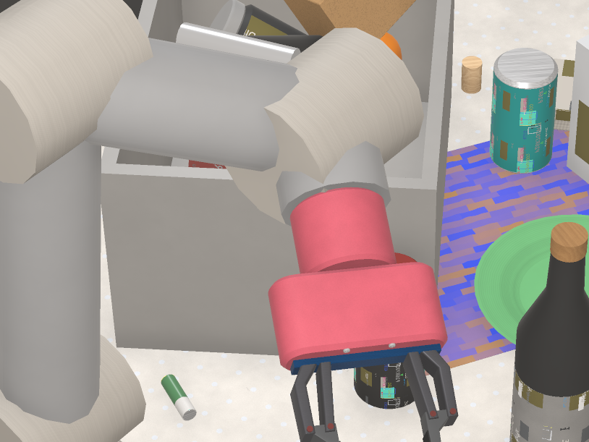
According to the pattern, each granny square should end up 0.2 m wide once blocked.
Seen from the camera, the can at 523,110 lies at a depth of 2.2 m.
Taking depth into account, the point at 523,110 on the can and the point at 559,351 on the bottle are 0.5 m apart.
